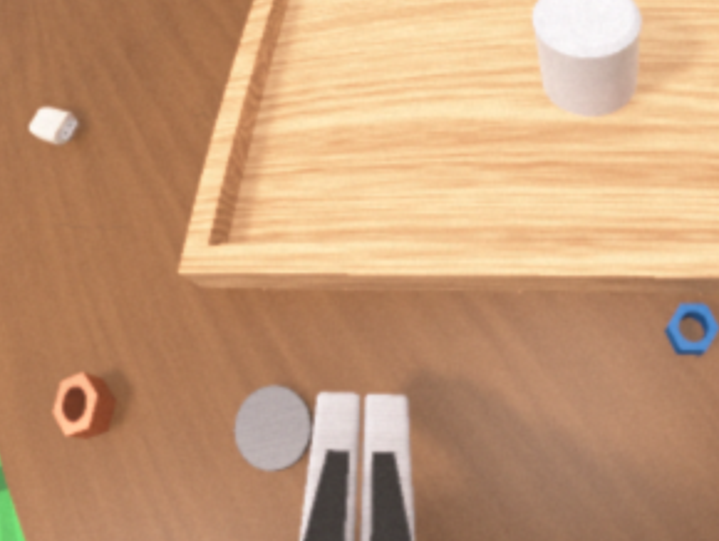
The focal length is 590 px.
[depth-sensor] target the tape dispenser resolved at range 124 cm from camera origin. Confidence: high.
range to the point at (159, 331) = 16 cm
